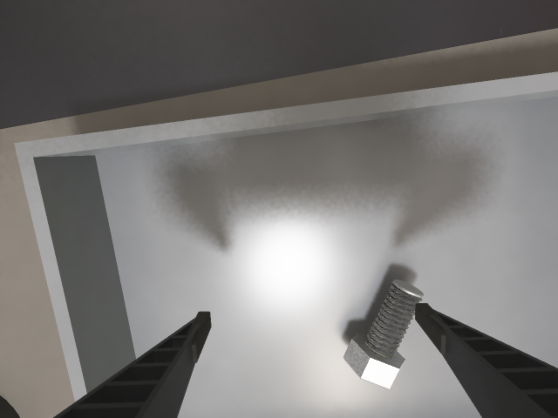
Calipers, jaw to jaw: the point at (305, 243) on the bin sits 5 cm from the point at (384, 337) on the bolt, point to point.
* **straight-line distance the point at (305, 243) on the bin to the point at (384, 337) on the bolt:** 5 cm
